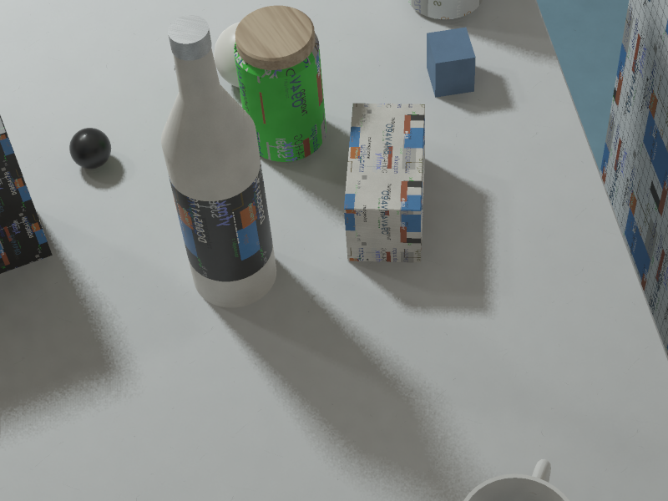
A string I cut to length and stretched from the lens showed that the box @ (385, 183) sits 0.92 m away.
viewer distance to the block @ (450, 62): 1.022 m.
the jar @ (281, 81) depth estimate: 0.942 m.
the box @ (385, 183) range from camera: 0.92 m.
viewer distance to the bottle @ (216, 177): 0.823 m.
